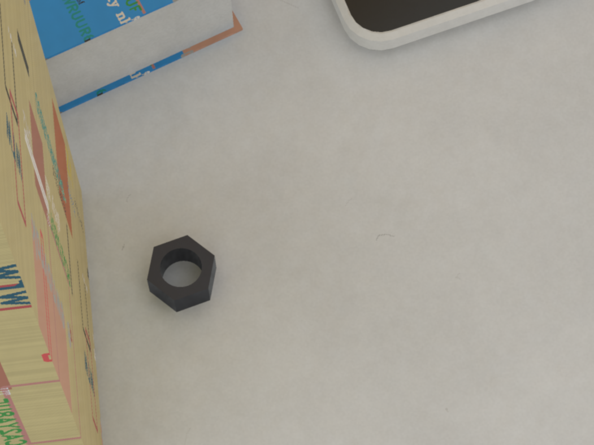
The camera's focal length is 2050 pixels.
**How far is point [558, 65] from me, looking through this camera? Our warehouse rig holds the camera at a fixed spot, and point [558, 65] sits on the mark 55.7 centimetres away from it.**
55.7 centimetres.

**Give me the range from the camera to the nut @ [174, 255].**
Approximately 53.1 centimetres.

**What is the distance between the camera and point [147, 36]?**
Approximately 54.4 centimetres.

